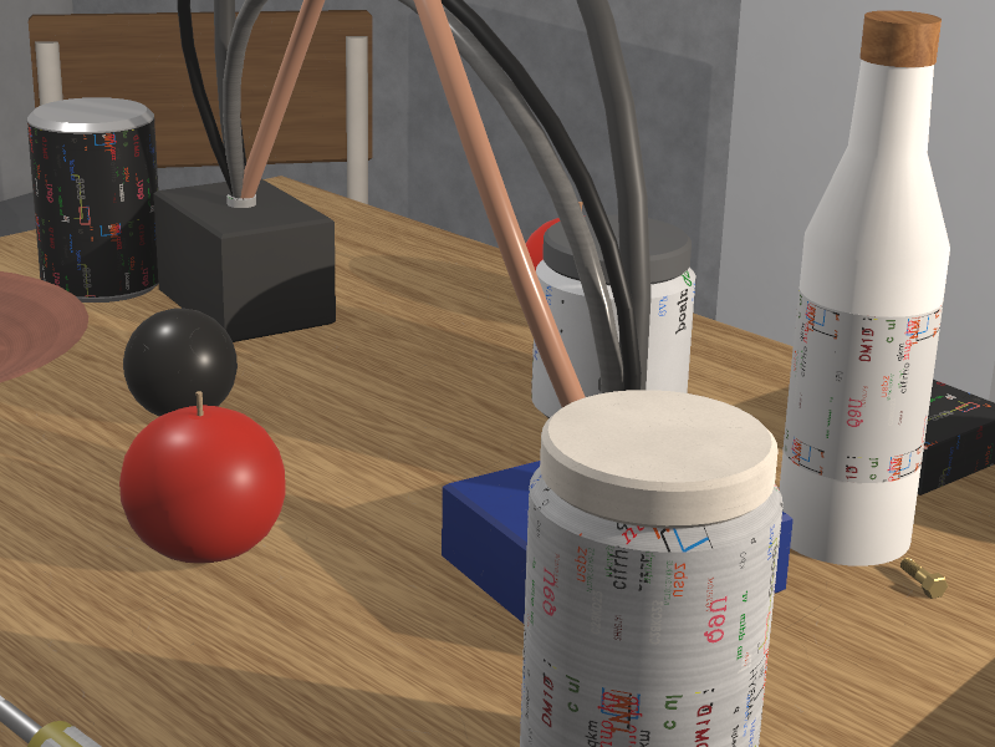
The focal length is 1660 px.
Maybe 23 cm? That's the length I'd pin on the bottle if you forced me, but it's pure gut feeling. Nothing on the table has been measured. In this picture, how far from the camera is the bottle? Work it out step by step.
Real size ≈ 23.4 cm
Opposite edges: (835, 562), (907, 12)
Apparent size = √((907 − 835)² + (562 − 12)²) = 555 px
Depth = focal length × real size ÷ apparent size = 1660 × 23.4 ÷ 555 = 70.0 cm
